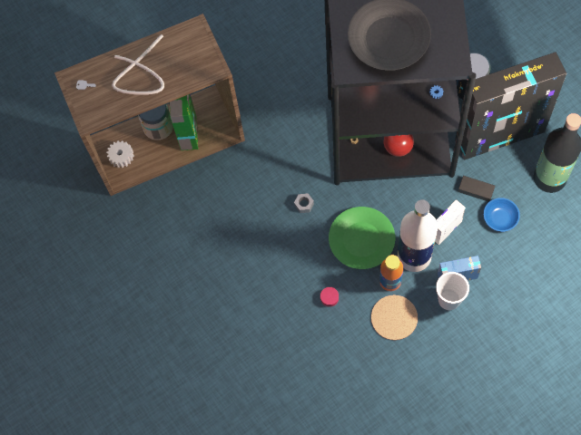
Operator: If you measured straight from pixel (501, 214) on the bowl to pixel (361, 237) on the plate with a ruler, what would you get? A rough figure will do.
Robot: Around 0.3 metres.
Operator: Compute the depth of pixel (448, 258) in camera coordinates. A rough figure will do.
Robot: Around 2.6 metres.
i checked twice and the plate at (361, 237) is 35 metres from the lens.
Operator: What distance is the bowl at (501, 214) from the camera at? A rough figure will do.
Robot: Around 2.6 metres.
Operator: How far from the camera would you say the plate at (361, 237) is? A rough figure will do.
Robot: 35 metres can't be right. It looks like about 2.6 metres.
